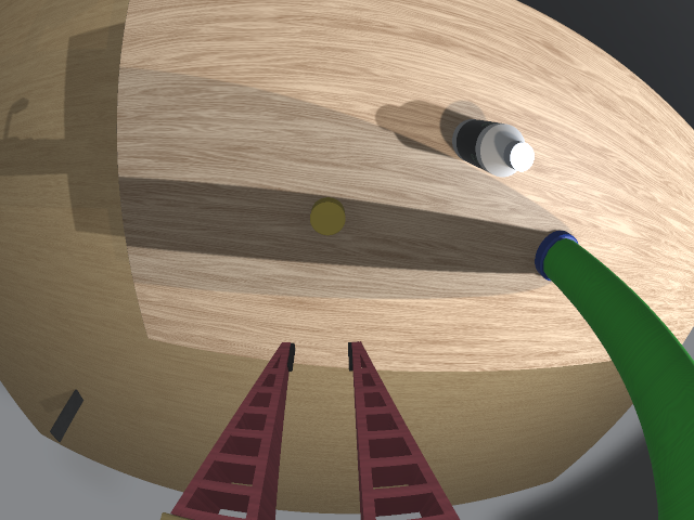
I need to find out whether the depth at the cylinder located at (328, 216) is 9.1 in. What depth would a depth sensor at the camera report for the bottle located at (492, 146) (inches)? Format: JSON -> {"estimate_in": 11.1}
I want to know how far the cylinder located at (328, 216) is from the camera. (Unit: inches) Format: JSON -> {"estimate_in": 15.3}
